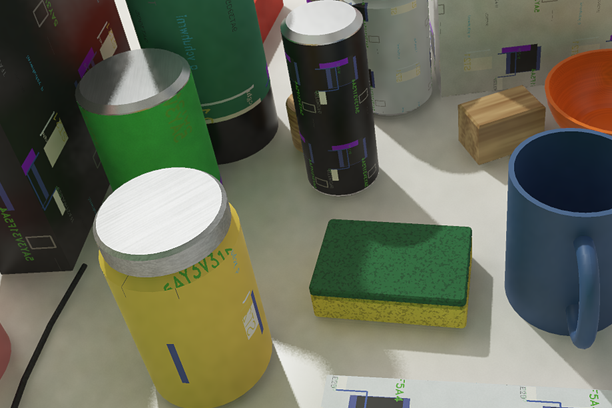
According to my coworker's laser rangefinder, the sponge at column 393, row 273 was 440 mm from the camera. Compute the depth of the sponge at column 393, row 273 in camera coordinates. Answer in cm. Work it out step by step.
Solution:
Depth = 44.0 cm (as stated)
Answer: 44.0 cm
